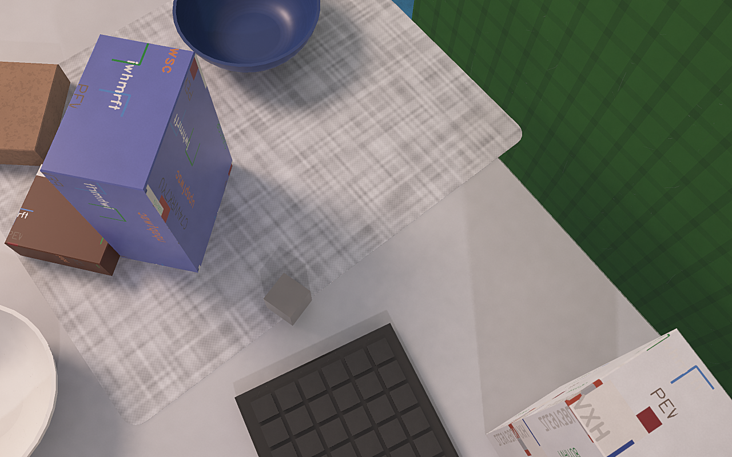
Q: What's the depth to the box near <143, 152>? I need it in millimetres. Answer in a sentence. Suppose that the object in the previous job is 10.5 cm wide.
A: Along the camera's viewing axis, the box near <143, 152> is 396 mm out.
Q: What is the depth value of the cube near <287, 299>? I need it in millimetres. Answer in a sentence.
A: The cube near <287, 299> sits 498 mm from the camera.
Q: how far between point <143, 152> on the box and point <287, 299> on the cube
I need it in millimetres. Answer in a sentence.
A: As the crow flies, point <143, 152> on the box to point <287, 299> on the cube is 162 mm.
